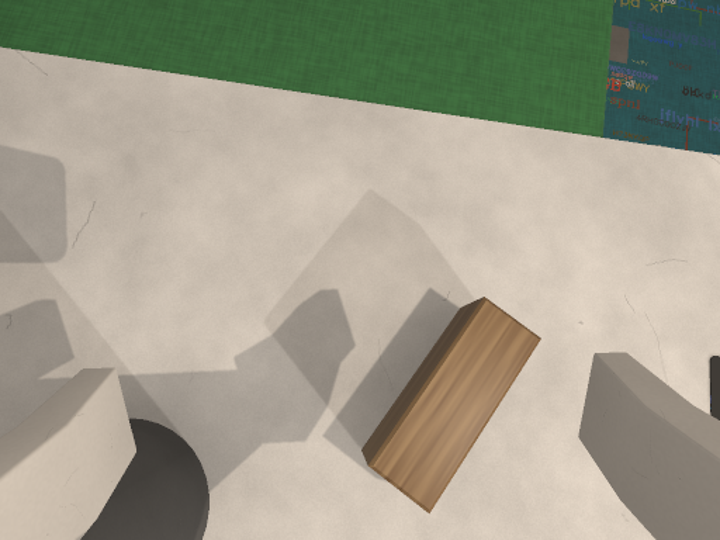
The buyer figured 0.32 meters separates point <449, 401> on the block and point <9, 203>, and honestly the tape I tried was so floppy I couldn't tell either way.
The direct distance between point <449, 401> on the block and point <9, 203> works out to 0.225 meters.
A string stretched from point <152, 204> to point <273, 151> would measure 0.065 meters.
